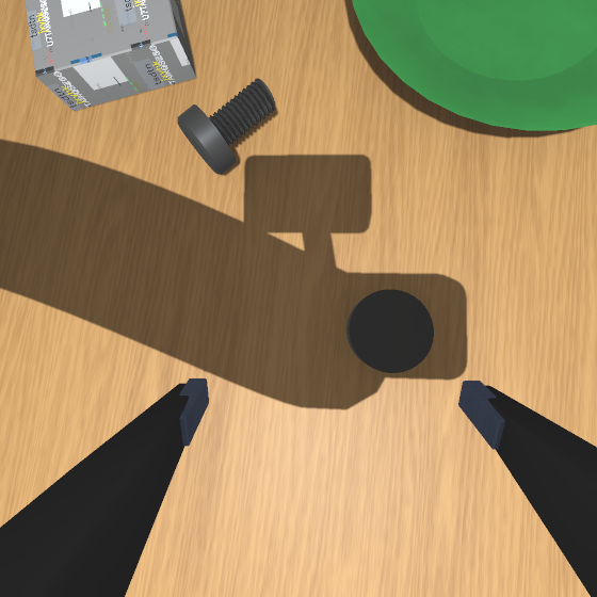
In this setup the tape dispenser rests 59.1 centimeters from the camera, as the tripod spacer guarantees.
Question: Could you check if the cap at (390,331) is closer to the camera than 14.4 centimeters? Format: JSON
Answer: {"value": false}

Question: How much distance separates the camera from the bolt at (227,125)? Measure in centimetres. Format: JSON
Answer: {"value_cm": 17.8}

